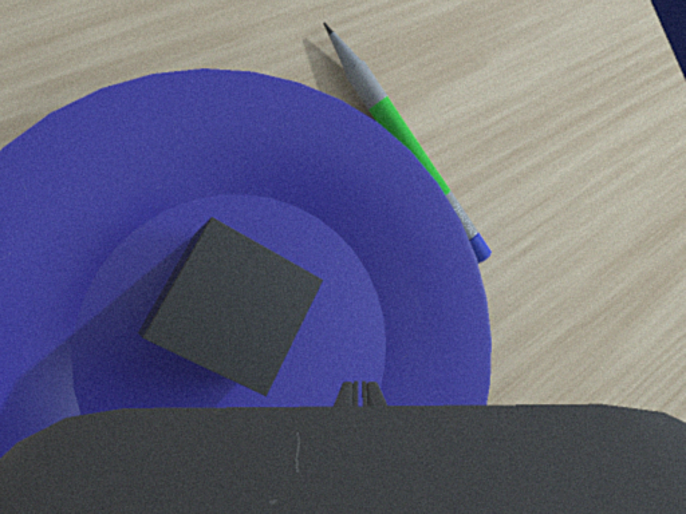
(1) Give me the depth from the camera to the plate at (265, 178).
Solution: 22.3 centimeters
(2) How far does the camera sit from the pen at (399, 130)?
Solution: 24.5 centimeters
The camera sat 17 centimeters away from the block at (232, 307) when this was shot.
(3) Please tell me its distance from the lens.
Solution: 17 centimeters
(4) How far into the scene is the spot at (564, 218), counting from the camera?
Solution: 28.5 centimeters
